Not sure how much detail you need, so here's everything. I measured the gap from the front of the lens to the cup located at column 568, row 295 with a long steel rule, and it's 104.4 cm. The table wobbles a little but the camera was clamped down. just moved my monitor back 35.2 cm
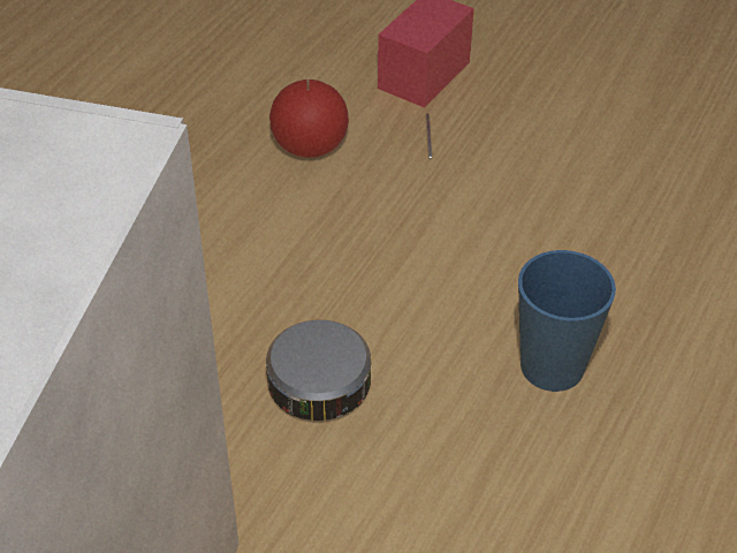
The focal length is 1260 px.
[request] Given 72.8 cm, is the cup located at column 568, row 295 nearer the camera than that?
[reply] no
